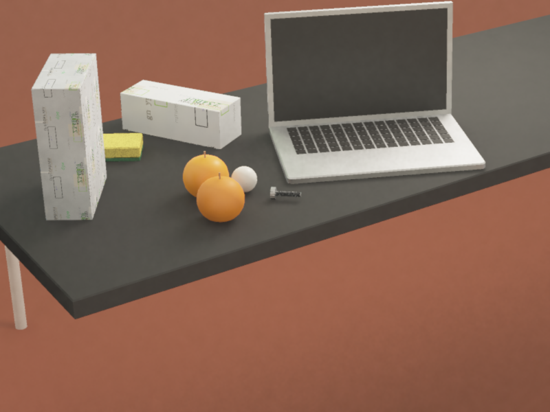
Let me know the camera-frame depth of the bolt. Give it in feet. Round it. 6
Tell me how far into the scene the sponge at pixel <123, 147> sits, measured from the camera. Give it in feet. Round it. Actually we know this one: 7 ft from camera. 7
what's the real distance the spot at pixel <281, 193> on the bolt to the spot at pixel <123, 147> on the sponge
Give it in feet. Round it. 1
